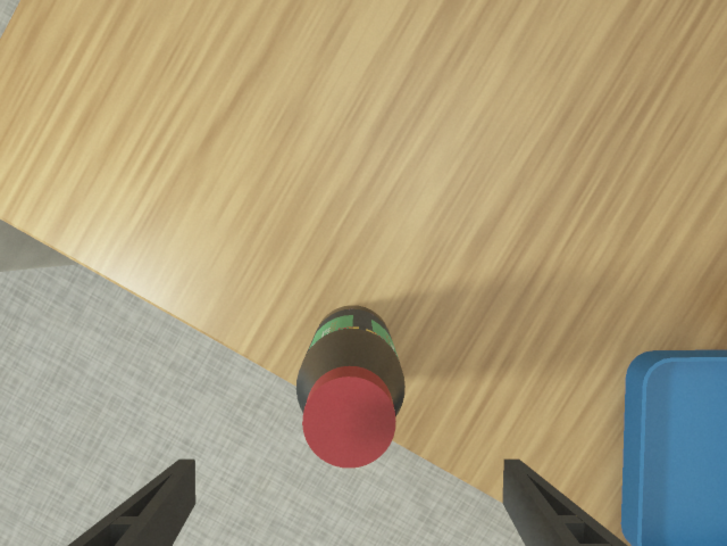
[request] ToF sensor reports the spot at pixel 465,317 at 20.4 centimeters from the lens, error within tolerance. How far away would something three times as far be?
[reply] It works out to 61.2 centimeters.
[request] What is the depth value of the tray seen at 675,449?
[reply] 20.7 centimeters.
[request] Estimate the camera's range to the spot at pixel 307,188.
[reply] 19.9 centimeters.
